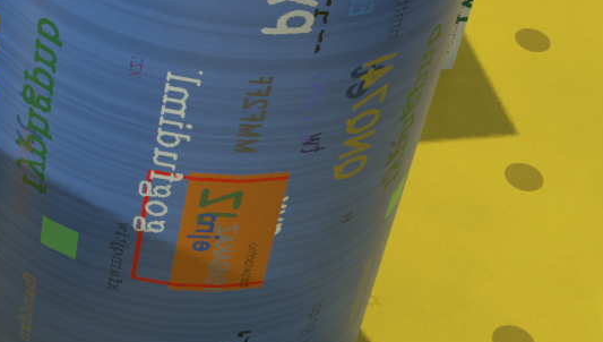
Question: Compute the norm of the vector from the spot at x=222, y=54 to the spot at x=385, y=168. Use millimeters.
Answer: 44

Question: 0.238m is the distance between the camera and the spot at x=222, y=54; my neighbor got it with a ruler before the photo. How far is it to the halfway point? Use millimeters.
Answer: 119

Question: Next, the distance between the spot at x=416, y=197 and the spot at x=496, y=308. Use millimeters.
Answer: 34

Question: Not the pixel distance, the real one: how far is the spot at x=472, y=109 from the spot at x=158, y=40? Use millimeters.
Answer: 179

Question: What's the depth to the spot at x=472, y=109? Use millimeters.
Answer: 406

